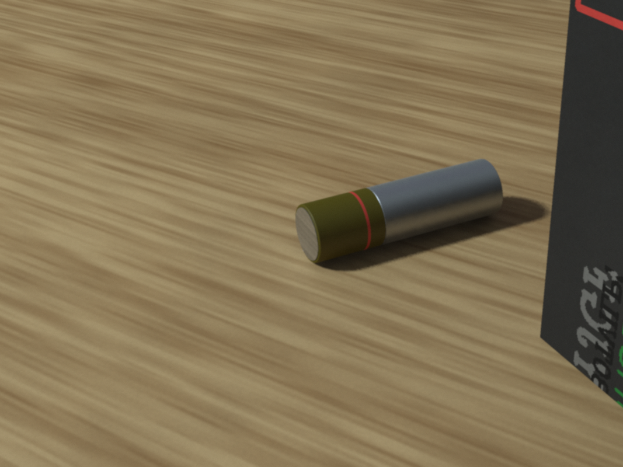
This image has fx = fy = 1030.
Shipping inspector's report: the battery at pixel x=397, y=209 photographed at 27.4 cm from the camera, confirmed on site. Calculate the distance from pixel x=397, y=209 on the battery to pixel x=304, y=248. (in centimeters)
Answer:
2.7 cm
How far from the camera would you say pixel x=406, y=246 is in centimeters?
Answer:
28.2 cm
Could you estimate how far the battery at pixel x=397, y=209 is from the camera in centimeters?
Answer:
27.4 cm
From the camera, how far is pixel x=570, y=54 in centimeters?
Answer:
20.5 cm
